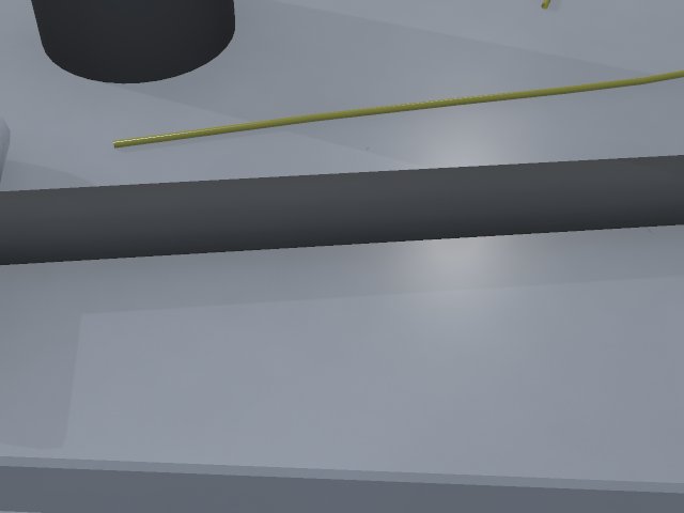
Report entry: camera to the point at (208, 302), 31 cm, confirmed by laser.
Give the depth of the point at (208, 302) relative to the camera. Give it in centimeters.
31 cm.
